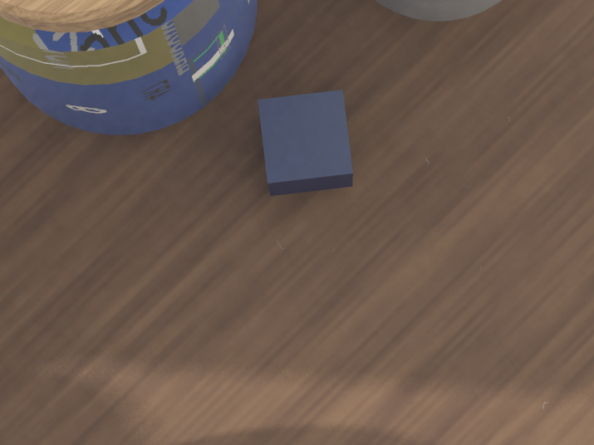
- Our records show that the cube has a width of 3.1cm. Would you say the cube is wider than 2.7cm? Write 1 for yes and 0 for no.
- 1
